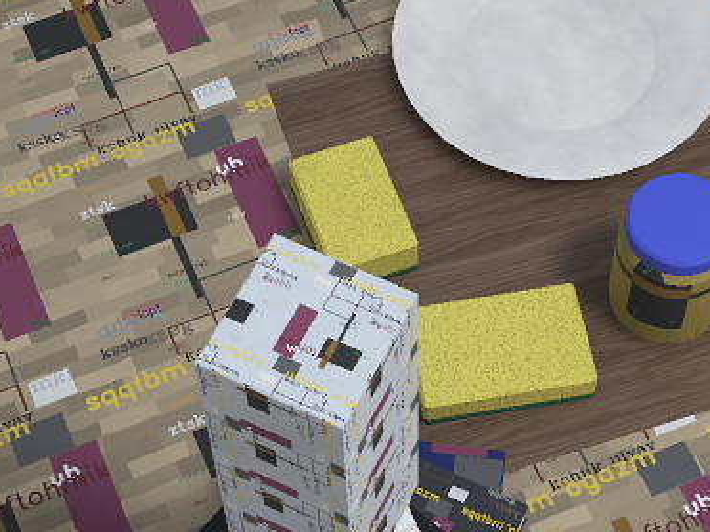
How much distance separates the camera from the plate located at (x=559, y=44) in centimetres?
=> 137.7 centimetres
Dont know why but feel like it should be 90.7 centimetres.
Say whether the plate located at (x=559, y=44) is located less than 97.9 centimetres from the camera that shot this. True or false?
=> False
